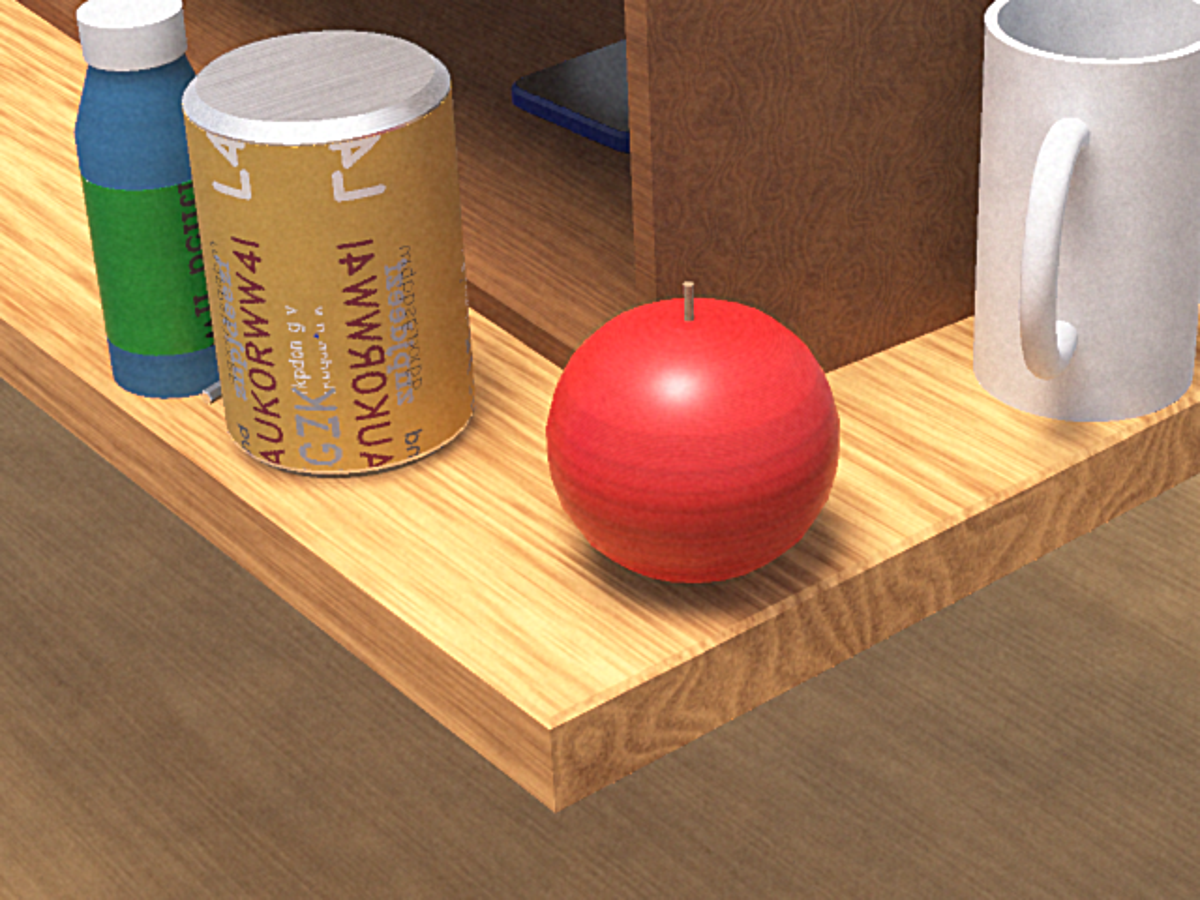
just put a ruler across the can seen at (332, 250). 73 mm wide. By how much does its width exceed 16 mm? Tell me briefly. Going by the figure you gave, it's 57 mm.
